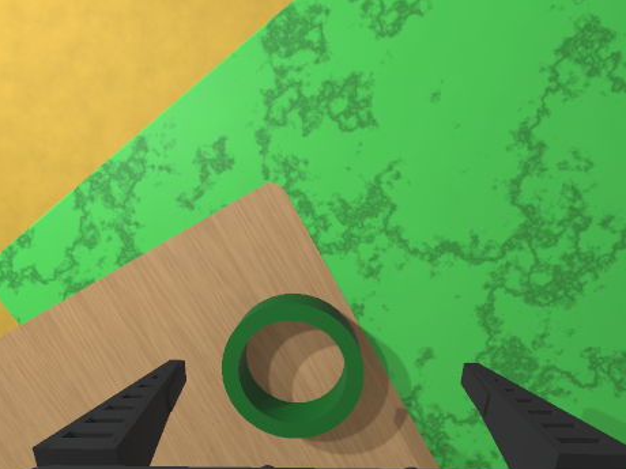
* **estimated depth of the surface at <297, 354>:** 25.8 centimeters.
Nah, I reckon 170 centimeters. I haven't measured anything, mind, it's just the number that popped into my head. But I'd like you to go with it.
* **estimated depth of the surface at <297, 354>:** 25.8 centimeters.
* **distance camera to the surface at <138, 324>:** 26 centimeters.
